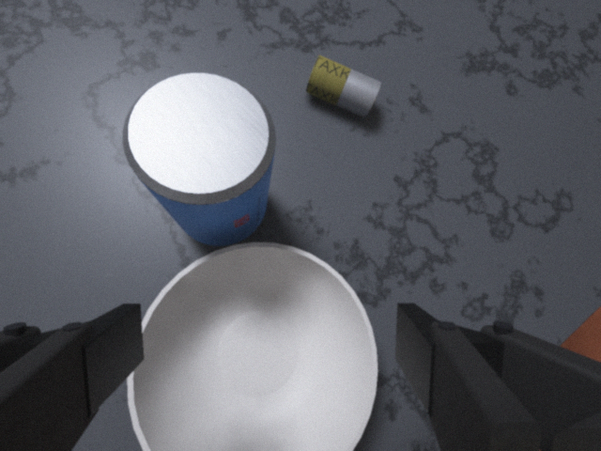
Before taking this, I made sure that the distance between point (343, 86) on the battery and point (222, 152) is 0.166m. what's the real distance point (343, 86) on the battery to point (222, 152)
Using the given value, 0.166m.
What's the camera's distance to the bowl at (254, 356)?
It's 0.225m away.
